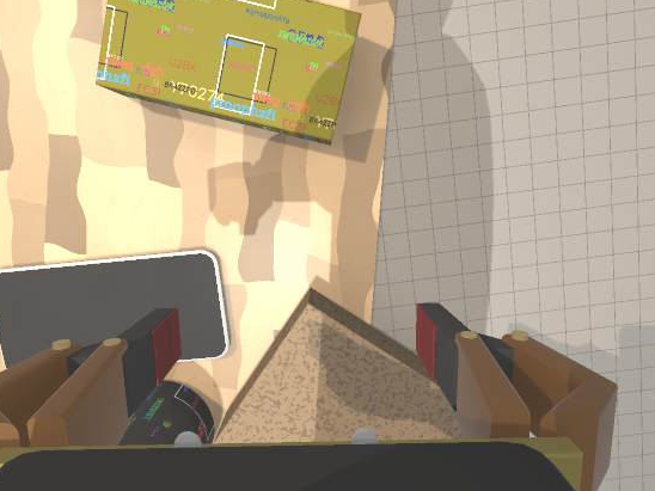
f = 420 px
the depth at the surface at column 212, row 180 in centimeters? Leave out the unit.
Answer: 27.7
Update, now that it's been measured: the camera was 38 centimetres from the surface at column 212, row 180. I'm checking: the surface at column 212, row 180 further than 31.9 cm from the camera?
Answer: Yes.
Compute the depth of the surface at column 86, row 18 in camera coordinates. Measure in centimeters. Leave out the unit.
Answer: 35.7
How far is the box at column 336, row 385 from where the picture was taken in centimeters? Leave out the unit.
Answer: 35.6
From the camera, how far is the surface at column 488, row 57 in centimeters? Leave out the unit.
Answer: 36.8
